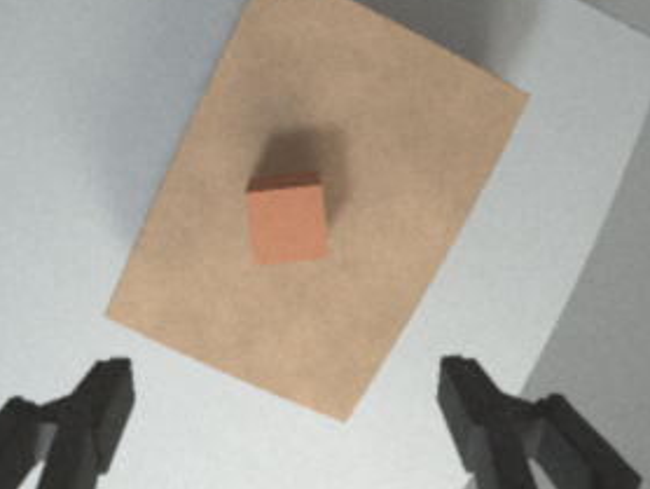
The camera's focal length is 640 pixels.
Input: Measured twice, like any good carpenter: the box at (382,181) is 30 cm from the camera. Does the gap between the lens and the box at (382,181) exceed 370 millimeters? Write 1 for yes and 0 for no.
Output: 0
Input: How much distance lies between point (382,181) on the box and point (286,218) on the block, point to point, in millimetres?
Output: About 56 millimeters.
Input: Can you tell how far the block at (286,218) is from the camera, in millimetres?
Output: About 269 millimeters.
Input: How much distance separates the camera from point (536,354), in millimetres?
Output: About 418 millimeters.
